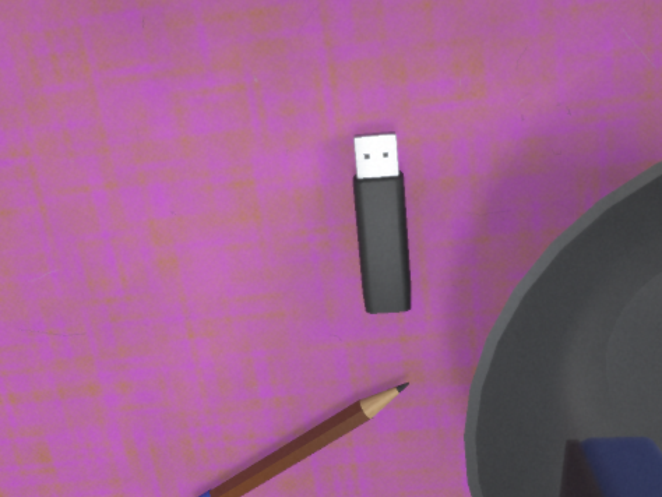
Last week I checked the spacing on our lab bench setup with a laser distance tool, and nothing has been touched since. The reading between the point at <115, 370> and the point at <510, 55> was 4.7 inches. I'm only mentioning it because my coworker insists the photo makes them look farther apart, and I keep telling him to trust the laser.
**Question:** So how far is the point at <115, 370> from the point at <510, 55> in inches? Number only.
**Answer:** 4.7

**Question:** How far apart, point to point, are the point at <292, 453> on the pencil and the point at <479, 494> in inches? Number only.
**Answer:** 2.1

